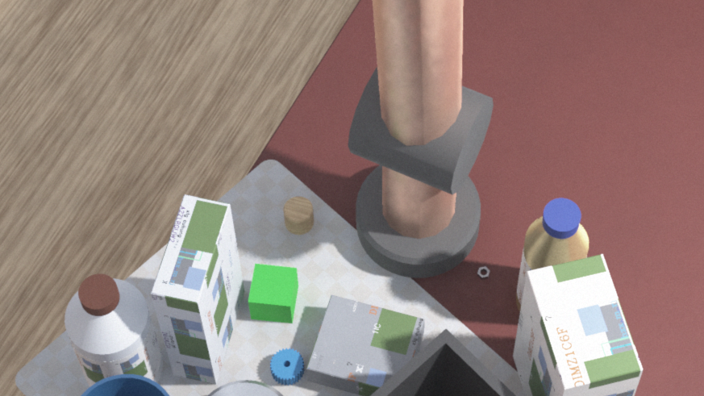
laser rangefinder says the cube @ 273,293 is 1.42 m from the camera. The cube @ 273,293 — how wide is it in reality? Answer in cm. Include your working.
Distance = 142.0 cm (given)
Edges: (250, 291), (296, 295)
Size in the image = √((296 − 250)² + (295 − 291)²) = 46 px
Focal length ≈ 1670 px
Actual size = distance × size in the image ÷ focal length = 142.0 × 46 ÷ 1670 = 3.9 cm
